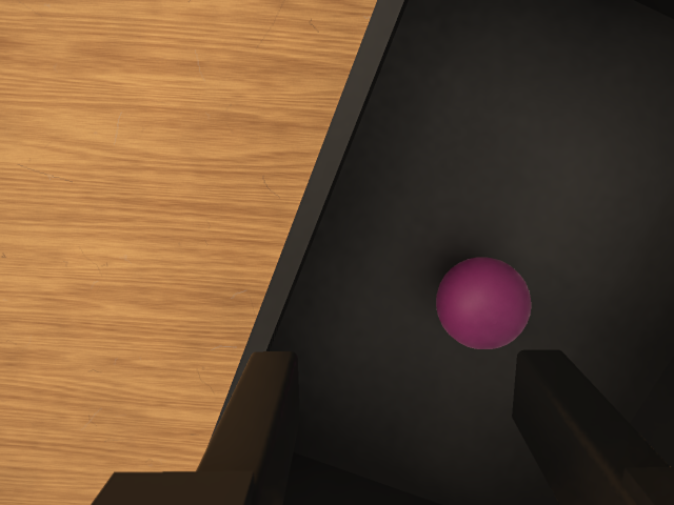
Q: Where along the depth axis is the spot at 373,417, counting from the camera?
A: 0.262 m or so.
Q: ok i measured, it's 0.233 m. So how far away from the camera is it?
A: The depth is 0.233 m.
